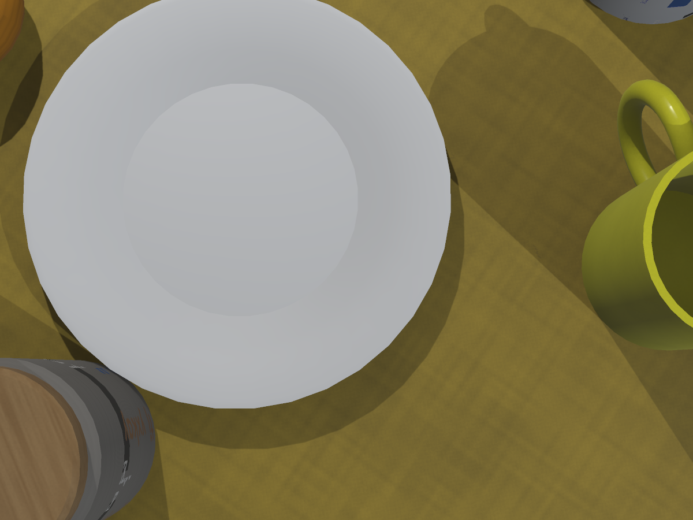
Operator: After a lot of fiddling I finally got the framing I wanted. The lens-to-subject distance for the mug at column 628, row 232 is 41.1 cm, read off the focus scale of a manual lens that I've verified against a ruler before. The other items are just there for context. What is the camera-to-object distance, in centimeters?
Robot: 41.1 cm.
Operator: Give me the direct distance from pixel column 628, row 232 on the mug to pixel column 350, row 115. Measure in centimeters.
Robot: Straight line: 14 cm.
